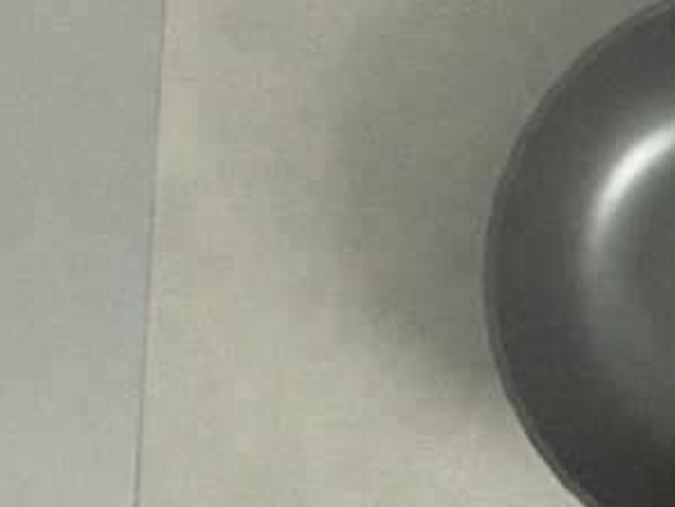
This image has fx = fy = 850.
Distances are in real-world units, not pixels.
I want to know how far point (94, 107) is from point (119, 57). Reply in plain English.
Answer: They're about 74 millimetres apart.
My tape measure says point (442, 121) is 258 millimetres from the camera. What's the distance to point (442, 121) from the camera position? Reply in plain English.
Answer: Using the given value, 258 millimetres.
